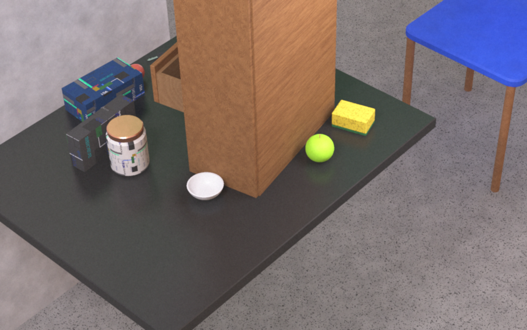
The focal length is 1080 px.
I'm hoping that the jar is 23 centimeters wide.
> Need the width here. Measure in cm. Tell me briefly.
Around 8 centimeters across.
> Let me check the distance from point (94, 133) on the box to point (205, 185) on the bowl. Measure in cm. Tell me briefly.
Close to 27 centimeters.
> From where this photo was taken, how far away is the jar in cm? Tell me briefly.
Approximately 230 centimeters.
